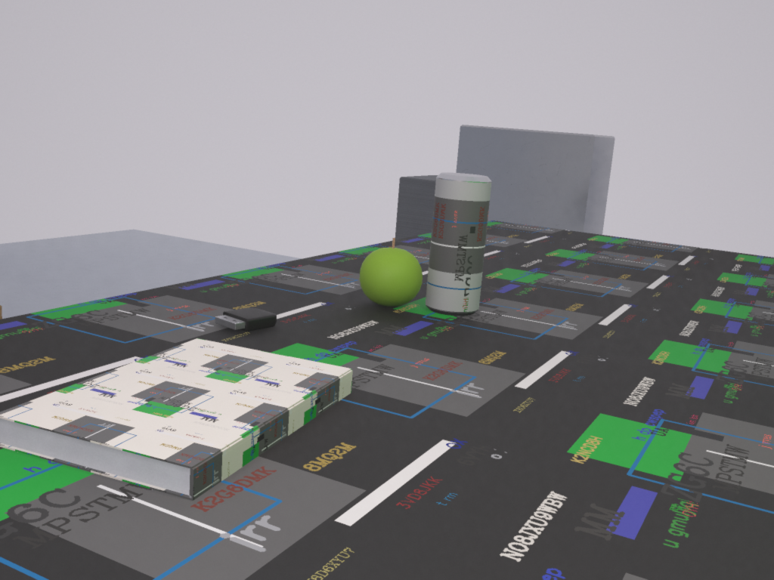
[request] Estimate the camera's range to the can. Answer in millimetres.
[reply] Roughly 760 mm
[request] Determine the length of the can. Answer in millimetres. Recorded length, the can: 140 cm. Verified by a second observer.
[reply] 140 cm can't be right. It looks like about 135 mm.
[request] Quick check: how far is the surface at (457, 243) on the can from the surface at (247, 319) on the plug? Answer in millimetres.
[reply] Roughly 216 mm
